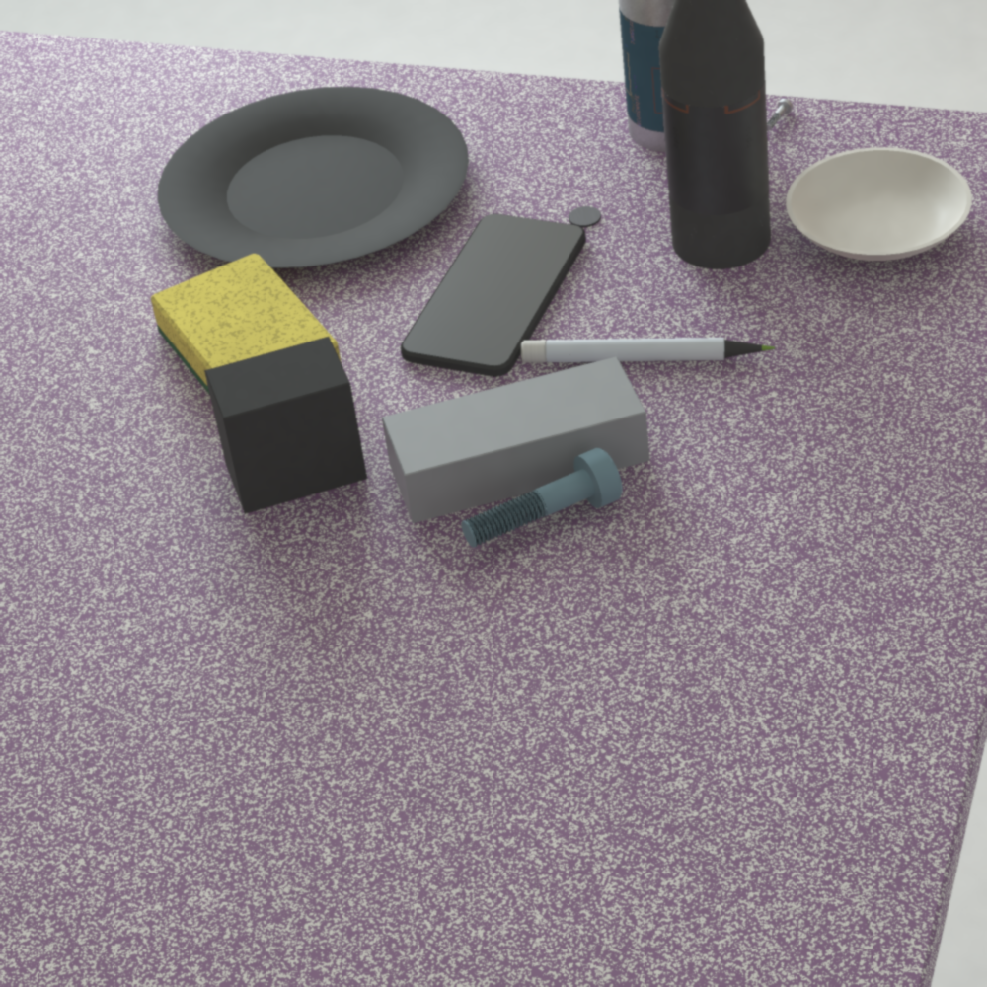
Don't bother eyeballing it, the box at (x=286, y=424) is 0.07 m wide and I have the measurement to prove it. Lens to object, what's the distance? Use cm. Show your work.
Real size: about 7.0 cm (as stated)
Edges: (221, 442), (354, 406)
Apparent size = sqrt((354 - 221)^2 + (442 - 406)^2) = 138 px
Focal length: about 2520 px
Depth = focal length * real size / apparent size = 2520 * 7.0 / 138 = 127.8 cm
